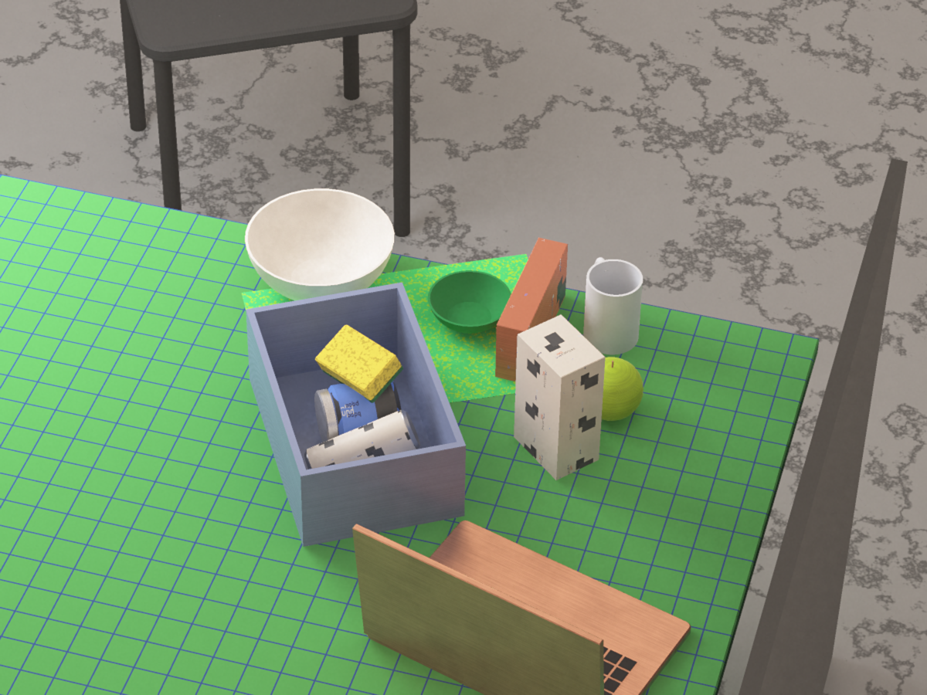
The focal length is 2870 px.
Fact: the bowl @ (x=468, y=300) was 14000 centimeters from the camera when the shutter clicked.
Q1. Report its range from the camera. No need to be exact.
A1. 14000 centimeters can't be right. It looks like about 375 centimeters.

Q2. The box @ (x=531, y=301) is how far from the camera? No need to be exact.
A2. 362 centimeters

